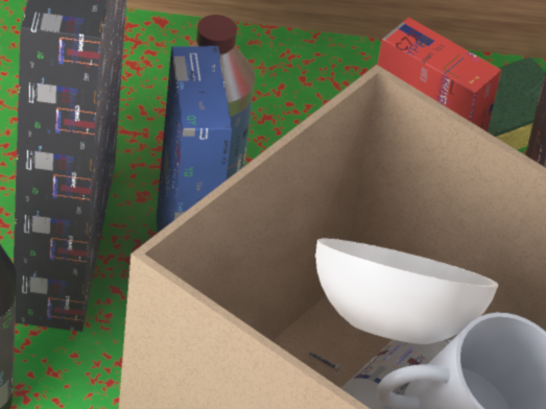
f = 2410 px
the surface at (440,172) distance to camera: 5.6 feet
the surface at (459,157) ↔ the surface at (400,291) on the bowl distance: 0.6 feet
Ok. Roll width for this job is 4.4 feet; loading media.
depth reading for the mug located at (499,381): 5.4 feet
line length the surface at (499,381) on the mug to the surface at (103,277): 1.2 feet
